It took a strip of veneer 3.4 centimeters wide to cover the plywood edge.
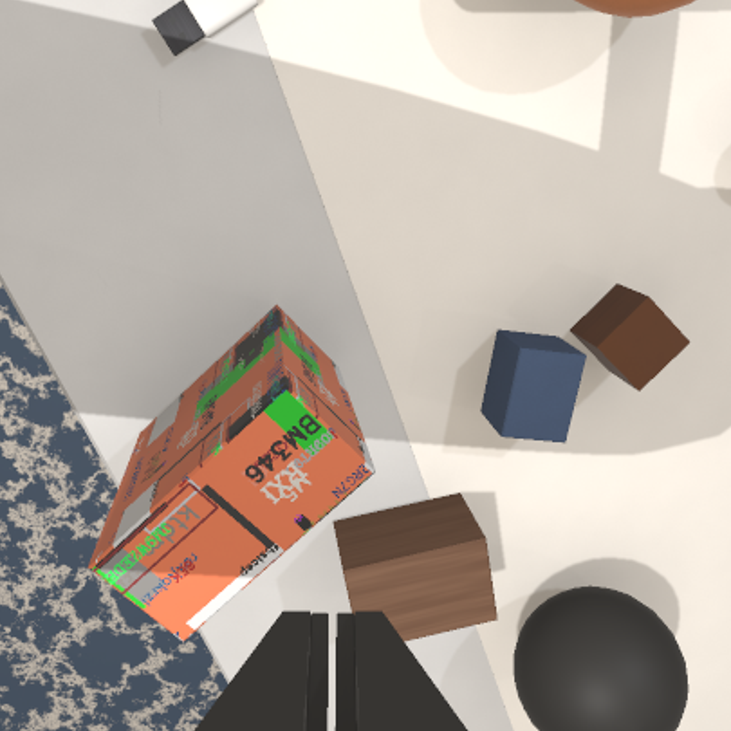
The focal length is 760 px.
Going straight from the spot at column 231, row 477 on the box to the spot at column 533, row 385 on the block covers 12.4 centimeters.
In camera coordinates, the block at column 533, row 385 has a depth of 27 centimeters.
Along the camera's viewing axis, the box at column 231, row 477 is 19.3 centimeters out.
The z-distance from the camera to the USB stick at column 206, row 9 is 23.8 centimeters.
